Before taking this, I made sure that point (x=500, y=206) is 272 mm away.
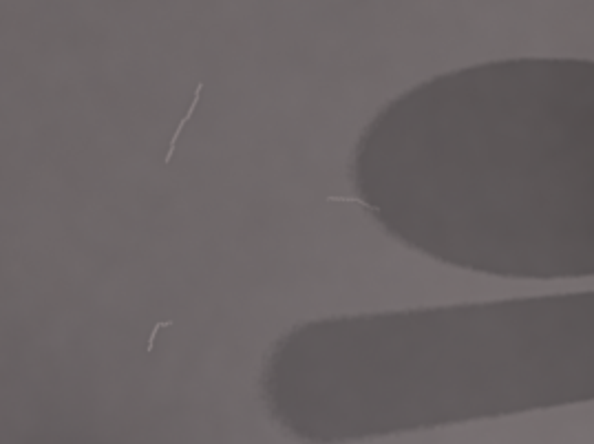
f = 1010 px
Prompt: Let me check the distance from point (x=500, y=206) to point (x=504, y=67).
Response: 37 mm.

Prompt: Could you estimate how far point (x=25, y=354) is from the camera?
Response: 217 mm.

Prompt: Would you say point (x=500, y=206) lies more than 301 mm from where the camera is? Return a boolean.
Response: False

